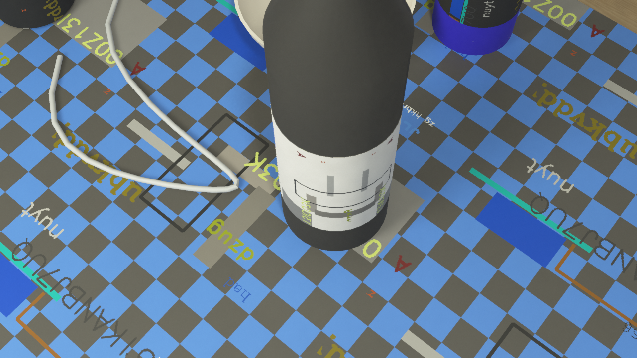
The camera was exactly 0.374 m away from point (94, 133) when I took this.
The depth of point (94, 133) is 0.374 m.
